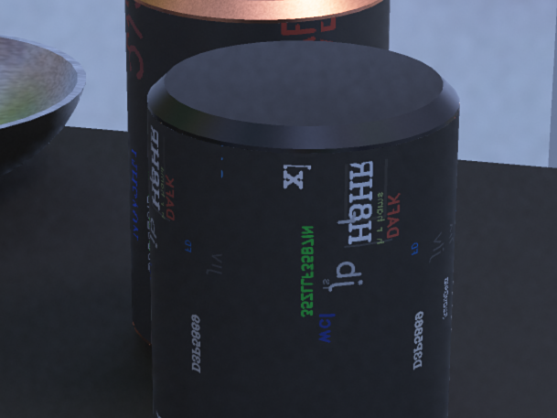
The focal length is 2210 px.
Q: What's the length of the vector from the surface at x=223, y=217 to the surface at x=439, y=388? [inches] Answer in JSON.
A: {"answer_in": 2.9}
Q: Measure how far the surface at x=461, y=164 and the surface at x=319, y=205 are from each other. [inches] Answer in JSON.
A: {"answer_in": 12}
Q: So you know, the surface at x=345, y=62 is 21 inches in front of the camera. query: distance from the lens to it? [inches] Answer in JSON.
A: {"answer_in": 21}
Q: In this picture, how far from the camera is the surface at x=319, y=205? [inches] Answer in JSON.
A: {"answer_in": 19.4}
